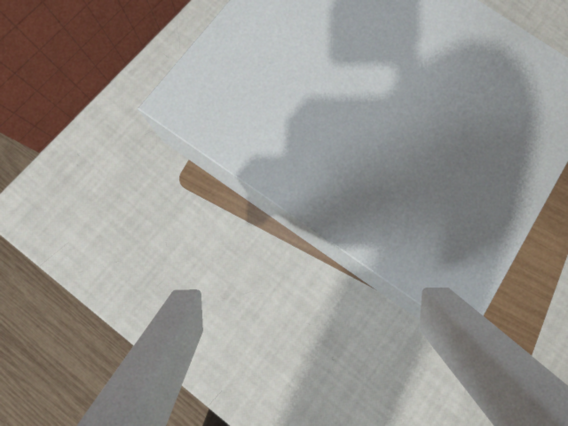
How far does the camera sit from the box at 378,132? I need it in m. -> I'd say 0.196 metres.
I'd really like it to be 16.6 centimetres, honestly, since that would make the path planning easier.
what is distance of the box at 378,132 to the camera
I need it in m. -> Looks like 0.196 metres.
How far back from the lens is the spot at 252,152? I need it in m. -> The depth is 0.19 metres.
